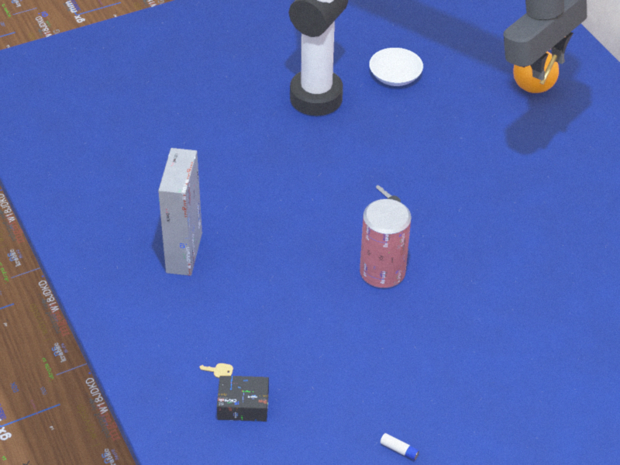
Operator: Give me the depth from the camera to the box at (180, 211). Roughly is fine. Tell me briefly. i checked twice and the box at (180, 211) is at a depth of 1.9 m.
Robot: From what you told me, 1.9 m.
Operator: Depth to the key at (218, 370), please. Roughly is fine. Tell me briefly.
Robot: 1.9 m from the camera.
